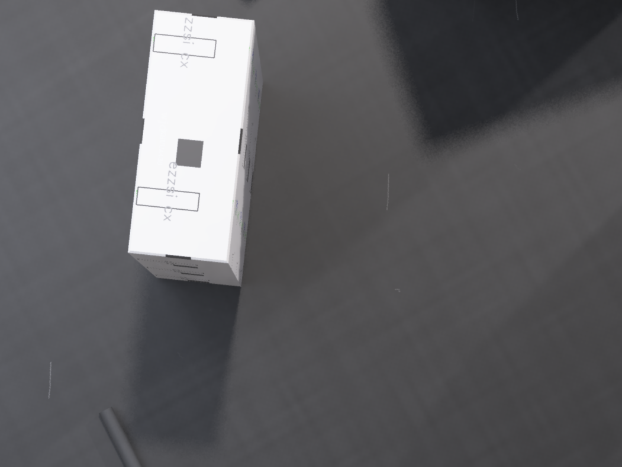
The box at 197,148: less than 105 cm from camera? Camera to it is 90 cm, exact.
yes

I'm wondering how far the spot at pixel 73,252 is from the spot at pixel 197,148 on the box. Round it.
about 18 cm

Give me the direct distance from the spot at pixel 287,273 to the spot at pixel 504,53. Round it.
about 13 cm

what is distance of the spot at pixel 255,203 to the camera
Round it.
about 107 cm

